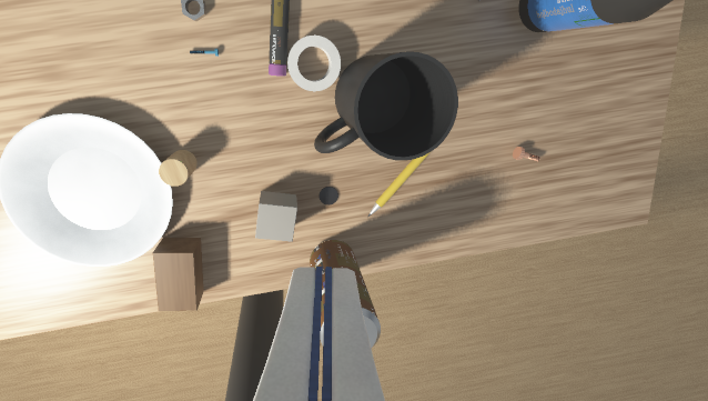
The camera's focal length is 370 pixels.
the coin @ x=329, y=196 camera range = 41cm
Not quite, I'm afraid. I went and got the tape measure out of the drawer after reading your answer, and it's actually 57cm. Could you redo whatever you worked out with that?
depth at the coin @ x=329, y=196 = 57cm
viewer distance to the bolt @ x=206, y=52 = 46cm
